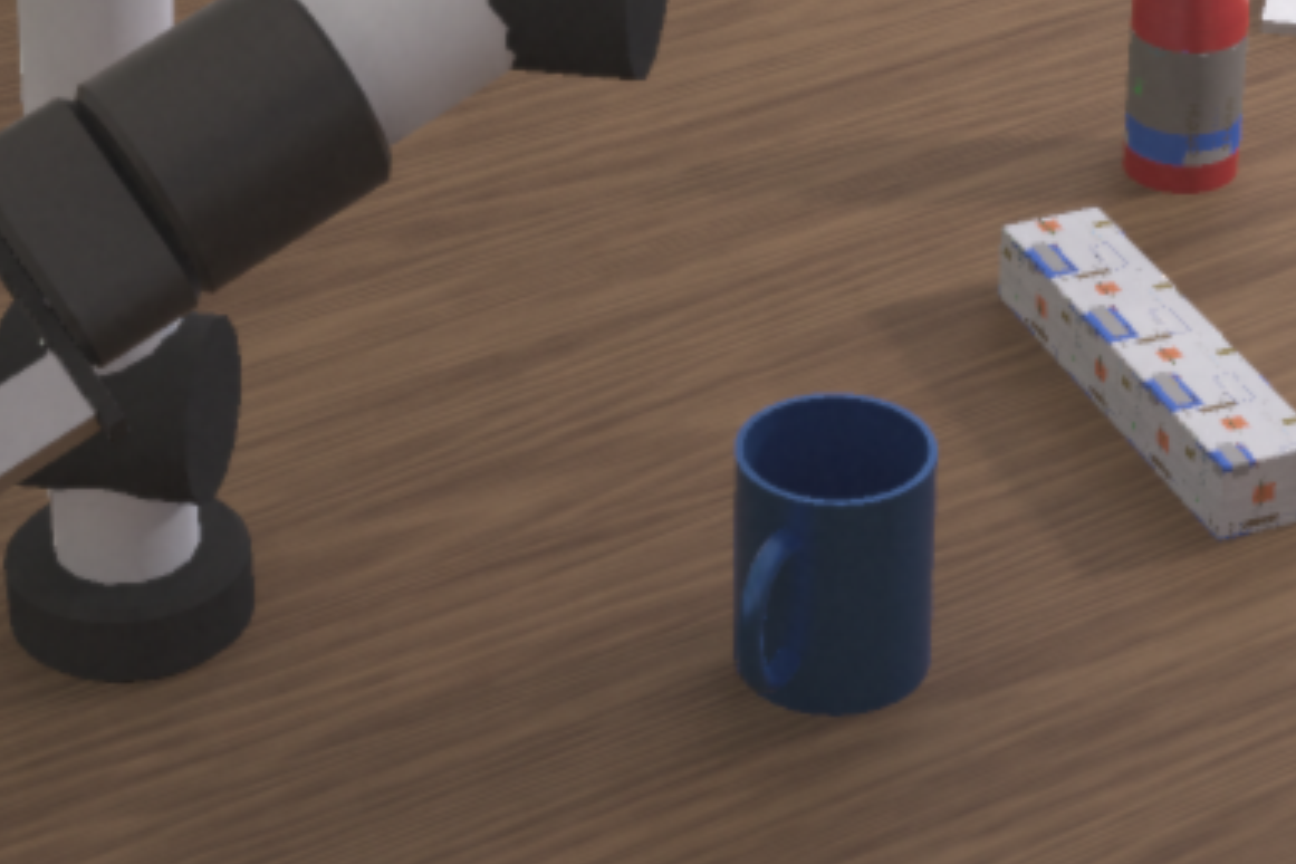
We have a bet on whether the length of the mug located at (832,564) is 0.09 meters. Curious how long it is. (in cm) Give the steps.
Distance ≈ 154.8 cm
Edges: (835, 393), (835, 714)
Apparent span = 714 - 393 = 321 px
Focal length ≈ 4080 px
Physical span = distance × apparent span / focal length = 154.8 × 321 / 4080 = 12.2 cm
